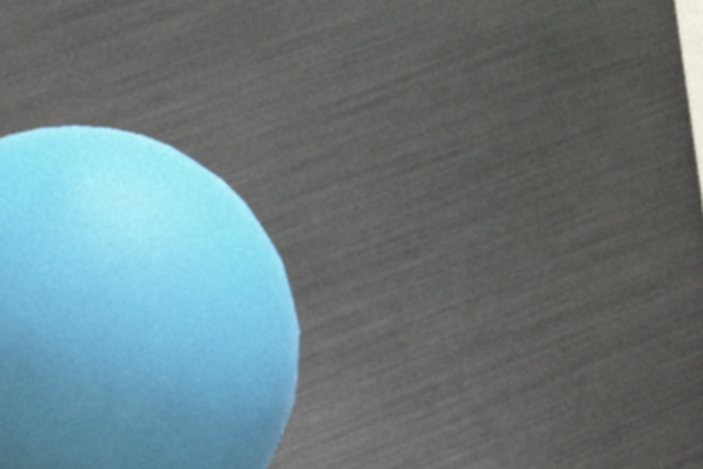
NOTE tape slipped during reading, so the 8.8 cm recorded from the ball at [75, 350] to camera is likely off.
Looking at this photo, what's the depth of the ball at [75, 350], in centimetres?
49.5 centimetres
